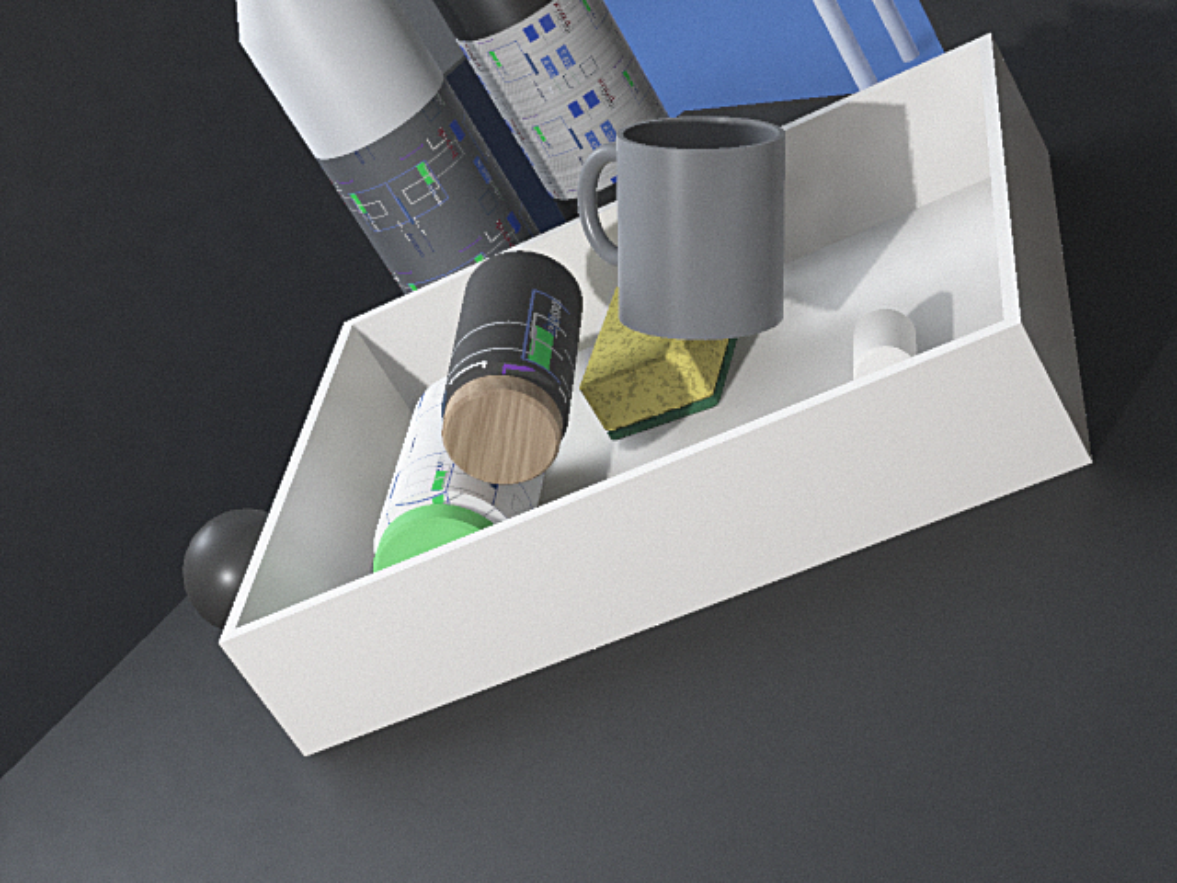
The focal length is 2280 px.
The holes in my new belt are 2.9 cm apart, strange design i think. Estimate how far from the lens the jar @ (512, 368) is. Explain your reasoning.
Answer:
Physical span ≈ 5.9 cm
Opposite edges: (451, 359), (573, 375)
Span in pixels = √((573 - 451)² + (375 - 359)²) = 123 px
Depth = focal length · physical span / span in pixels = 2280 · 5.9 / 123 = 109.4 cm
